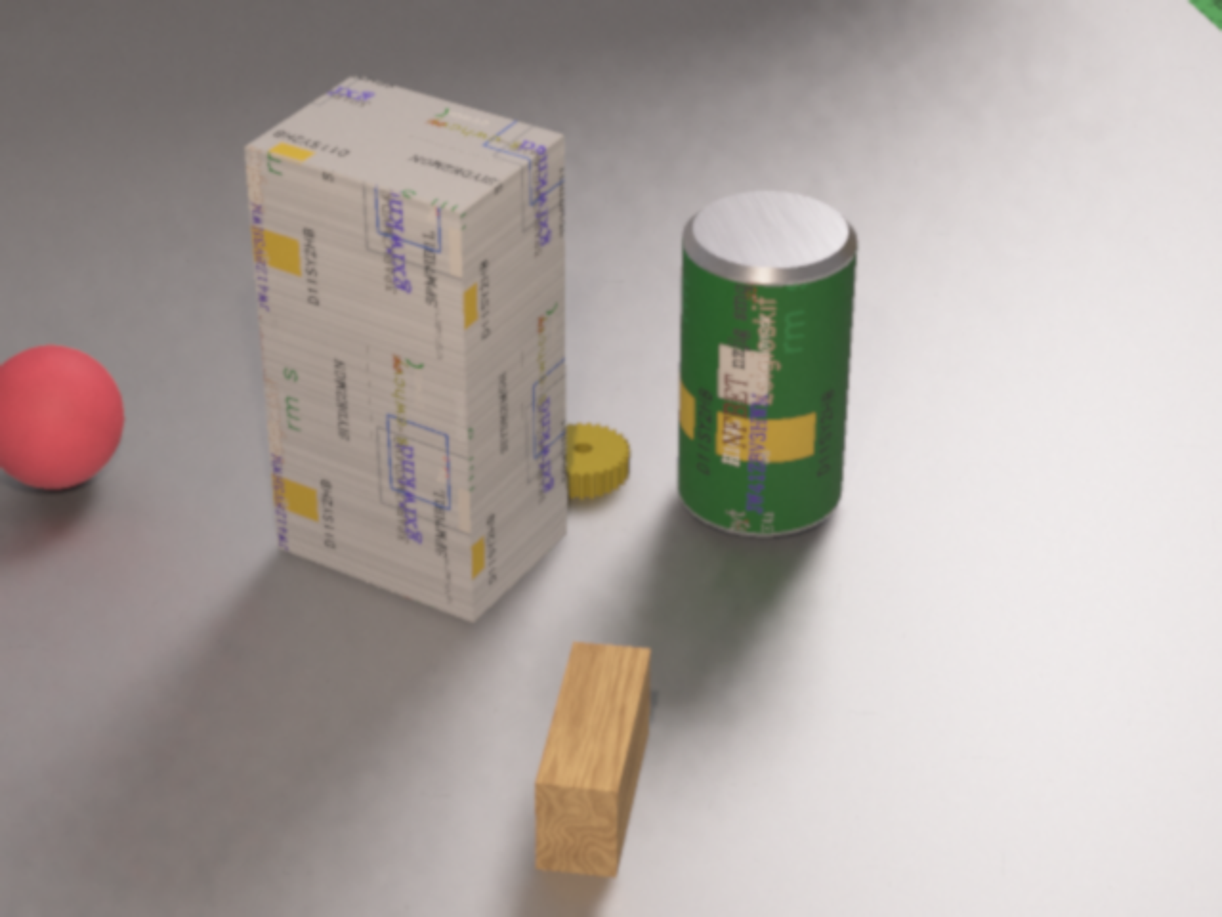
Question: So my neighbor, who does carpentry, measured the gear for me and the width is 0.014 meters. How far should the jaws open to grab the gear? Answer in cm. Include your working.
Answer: Real size ~ 1.4 cm, as given
So the width is 1.4 cm.
